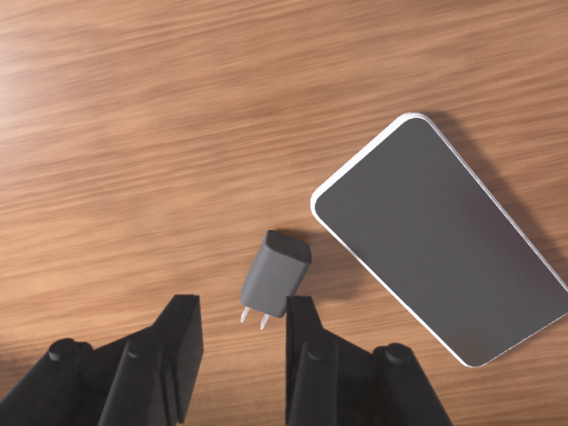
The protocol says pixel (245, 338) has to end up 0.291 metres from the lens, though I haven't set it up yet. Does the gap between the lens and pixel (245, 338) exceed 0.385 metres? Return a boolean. False
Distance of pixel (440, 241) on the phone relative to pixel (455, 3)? 0.12 metres
